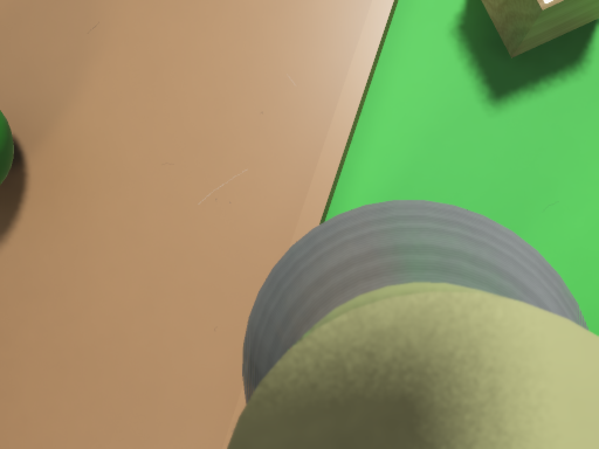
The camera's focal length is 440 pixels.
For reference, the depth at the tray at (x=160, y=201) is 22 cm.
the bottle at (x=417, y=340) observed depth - 3.3 cm
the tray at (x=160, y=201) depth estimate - 22 cm
